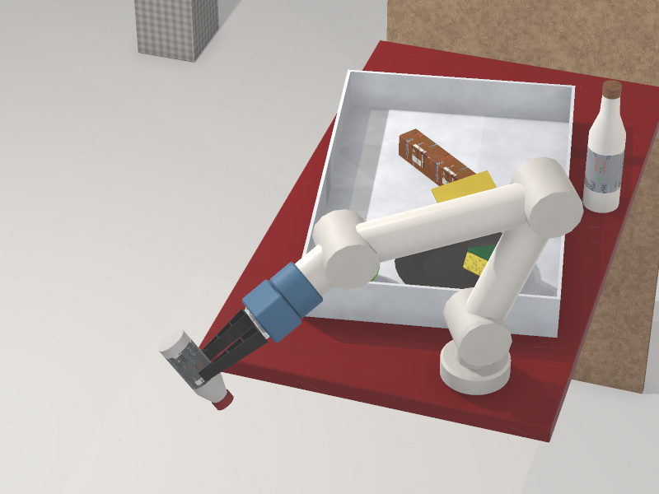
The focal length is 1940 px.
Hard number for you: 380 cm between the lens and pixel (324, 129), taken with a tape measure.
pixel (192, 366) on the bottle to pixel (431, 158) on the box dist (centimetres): 56
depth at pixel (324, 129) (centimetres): 380
